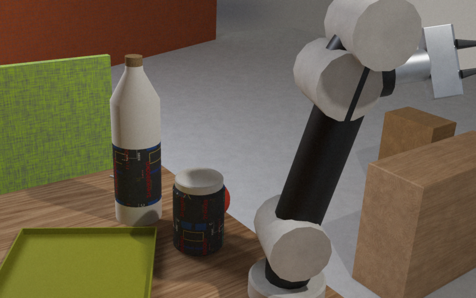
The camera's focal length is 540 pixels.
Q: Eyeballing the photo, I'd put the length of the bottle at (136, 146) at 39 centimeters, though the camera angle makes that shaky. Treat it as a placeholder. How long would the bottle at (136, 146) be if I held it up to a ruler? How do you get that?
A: Depth ~ 96.4 cm
Edges: (134, 54), (137, 226)
Size in the image = sqrt((137 - 134)**2 + (226 - 54)**2) = 172 px
True size = depth * size in the image / focal length = 96.4 * 172 / 540 = 30.7 cm
